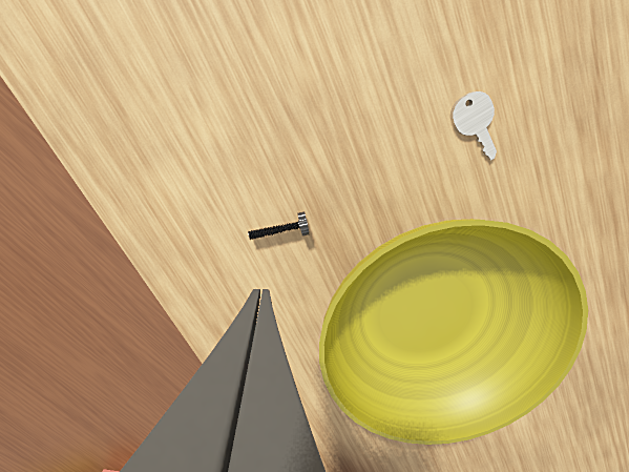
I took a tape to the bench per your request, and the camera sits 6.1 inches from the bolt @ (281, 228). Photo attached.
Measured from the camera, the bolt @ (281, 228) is 6.1 inches away.
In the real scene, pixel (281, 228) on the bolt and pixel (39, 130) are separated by 4.5 inches, point to point.
